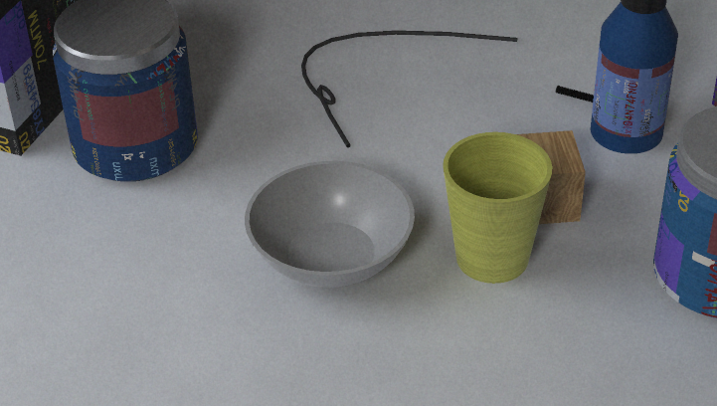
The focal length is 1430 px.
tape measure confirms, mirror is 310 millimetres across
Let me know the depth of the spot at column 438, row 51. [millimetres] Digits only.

1092

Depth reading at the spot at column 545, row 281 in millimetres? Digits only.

904

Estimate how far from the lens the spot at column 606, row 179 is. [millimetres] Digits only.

976

